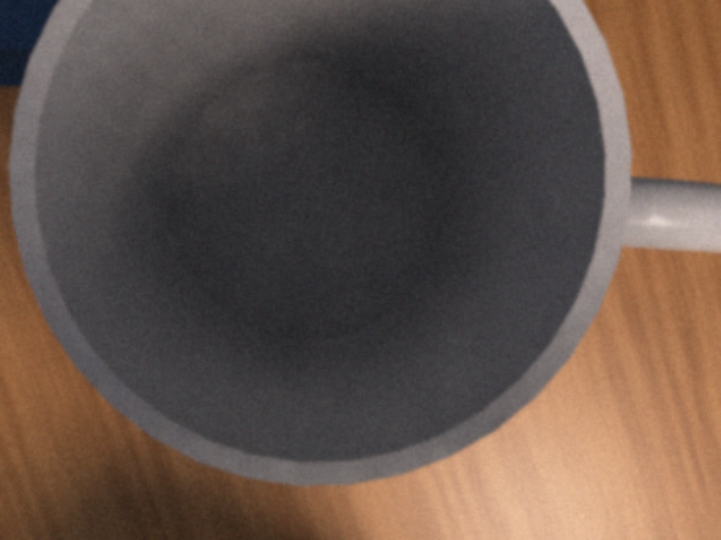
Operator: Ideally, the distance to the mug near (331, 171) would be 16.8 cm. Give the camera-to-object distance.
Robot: 19.5 cm
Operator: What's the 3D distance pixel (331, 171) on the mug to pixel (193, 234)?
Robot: 3.7 cm
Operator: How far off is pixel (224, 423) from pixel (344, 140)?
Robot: 10.5 cm
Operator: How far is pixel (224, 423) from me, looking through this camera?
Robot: 10.5 cm
